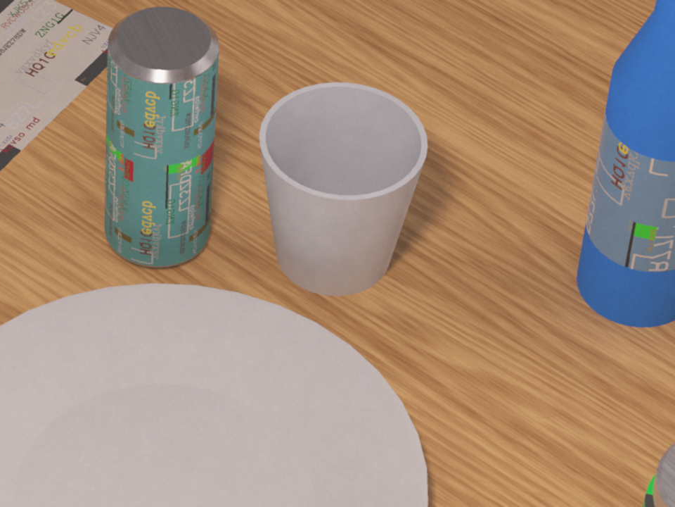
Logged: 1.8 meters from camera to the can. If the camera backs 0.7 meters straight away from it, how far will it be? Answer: 2.5 meters
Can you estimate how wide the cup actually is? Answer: 0.09 meters
